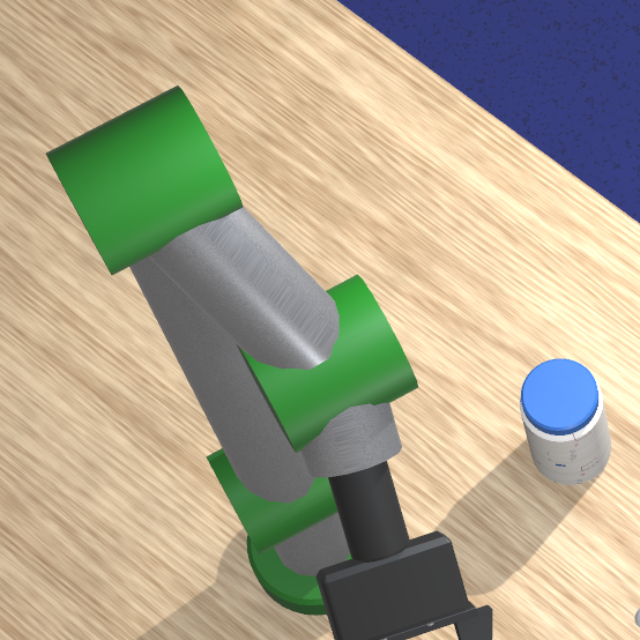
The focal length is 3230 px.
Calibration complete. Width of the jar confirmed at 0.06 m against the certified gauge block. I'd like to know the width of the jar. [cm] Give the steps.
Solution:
True span = 6.0 cm (given)
No estimate is needed, so the answer is 6.0 cm.
